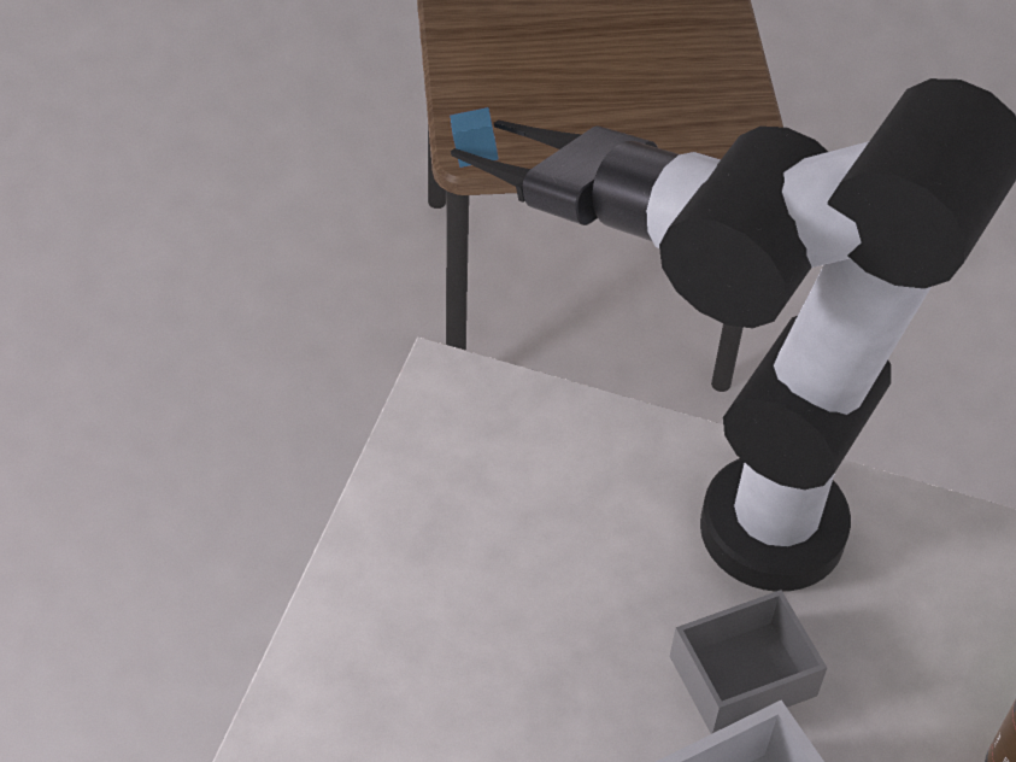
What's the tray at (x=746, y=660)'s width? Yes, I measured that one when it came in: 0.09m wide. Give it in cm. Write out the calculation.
Physical size ≈ 9.0 cm (your figure)
There's nothing to calculate: the width is 9.0 cm.
